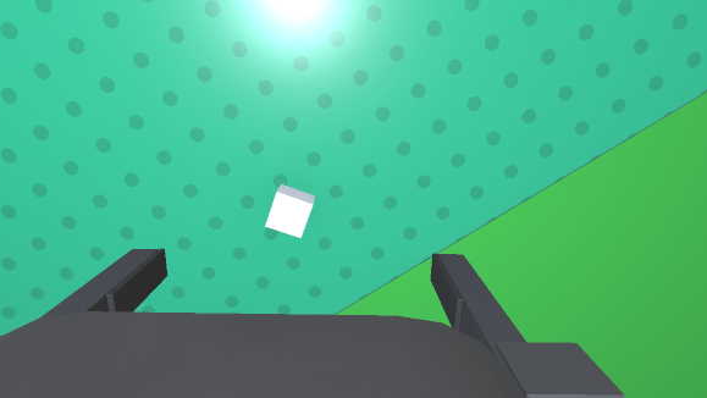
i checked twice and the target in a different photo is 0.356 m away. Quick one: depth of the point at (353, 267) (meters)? Approx. 0.268 m
